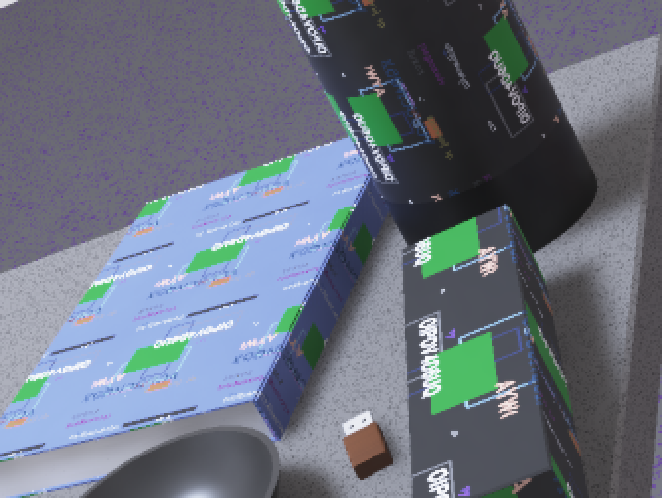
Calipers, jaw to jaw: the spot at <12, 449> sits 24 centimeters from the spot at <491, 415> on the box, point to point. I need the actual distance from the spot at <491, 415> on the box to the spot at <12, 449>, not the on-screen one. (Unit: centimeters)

24 centimeters

